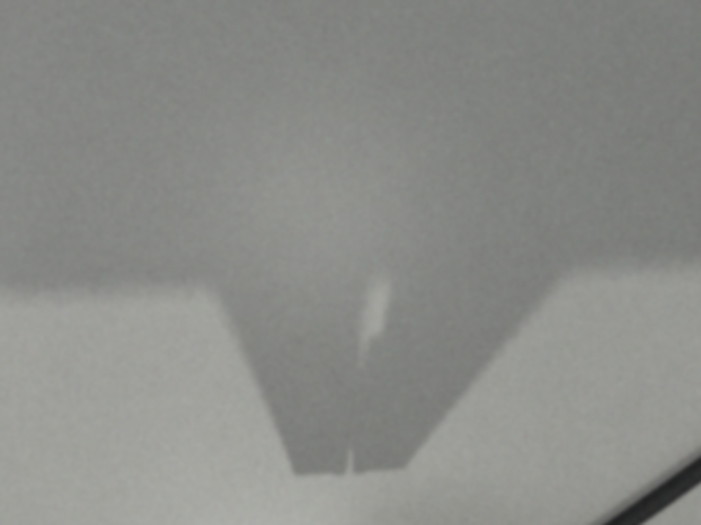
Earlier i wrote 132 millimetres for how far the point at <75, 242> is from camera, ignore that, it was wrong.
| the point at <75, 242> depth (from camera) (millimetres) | 133 |
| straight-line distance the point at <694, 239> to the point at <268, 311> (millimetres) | 65 |
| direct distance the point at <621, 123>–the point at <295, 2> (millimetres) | 50 |
